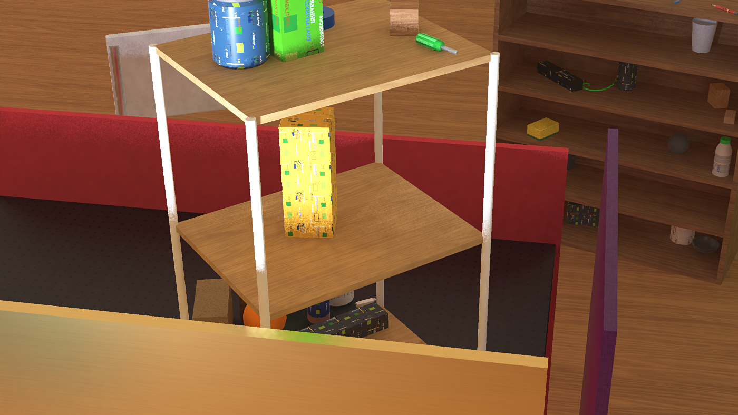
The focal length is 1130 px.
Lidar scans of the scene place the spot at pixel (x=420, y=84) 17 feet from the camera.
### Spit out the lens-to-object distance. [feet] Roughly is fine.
17 feet

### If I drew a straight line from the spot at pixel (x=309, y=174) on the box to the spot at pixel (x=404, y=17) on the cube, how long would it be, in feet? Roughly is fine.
1 foot

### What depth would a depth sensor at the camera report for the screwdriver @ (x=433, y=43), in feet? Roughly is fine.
6 feet

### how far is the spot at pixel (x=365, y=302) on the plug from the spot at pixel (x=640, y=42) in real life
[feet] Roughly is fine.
6 feet

